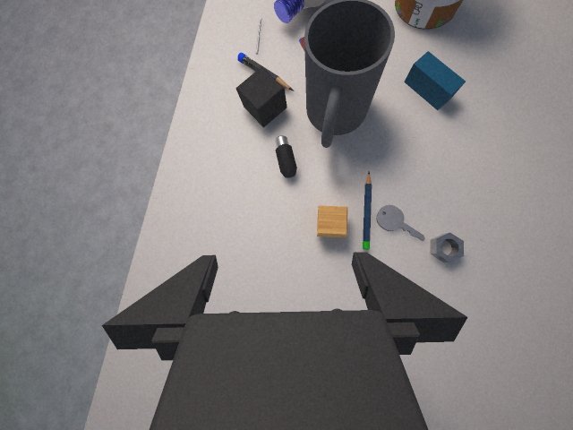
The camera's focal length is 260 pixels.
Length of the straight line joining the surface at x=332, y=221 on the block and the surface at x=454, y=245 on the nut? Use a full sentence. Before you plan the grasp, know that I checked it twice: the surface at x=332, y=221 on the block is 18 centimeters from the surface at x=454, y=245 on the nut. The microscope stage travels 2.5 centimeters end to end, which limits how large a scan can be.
The vector from the surface at x=332, y=221 on the block to the surface at x=454, y=245 on the nut has a length of 18 centimeters.

